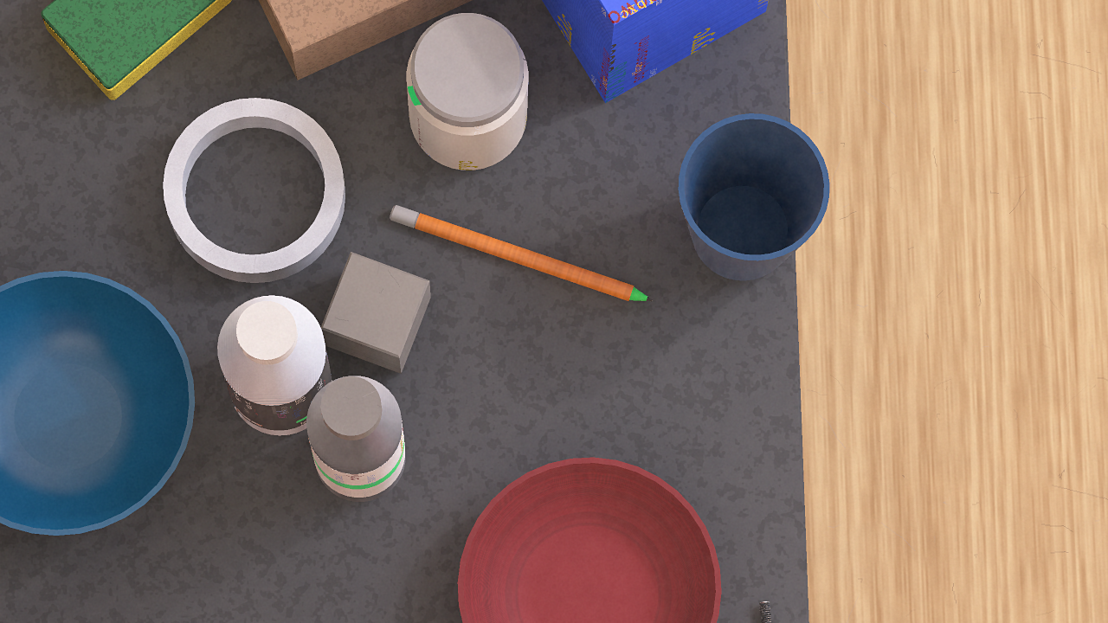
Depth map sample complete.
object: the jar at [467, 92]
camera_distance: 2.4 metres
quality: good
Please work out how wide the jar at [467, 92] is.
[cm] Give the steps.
Distance from the camera = 240.0 cm (given)
Endpoints: (408, 91), (527, 91)
Apparent size = 527 − 408 = 119 px
Focal length ≈ 4050 px
Actual size = distance from the camera × apparent size ÷ focal length = 240.0 × 119 ÷ 4050 = 7.1 cm
